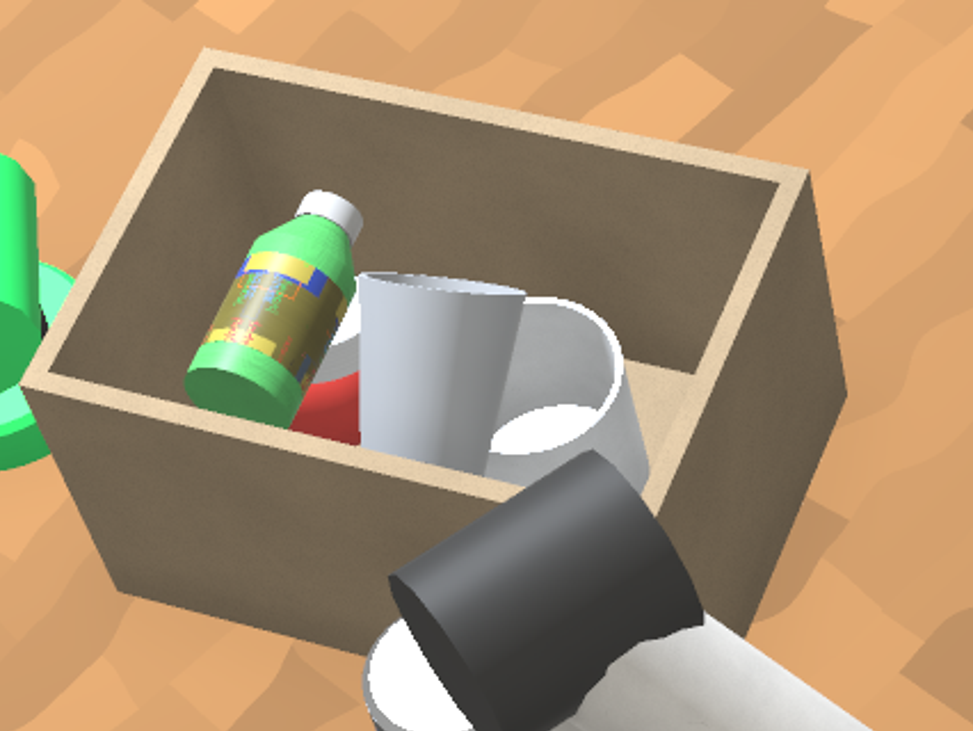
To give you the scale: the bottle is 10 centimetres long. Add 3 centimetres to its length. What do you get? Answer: 13 centimetres
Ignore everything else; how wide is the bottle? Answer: 4 centimetres
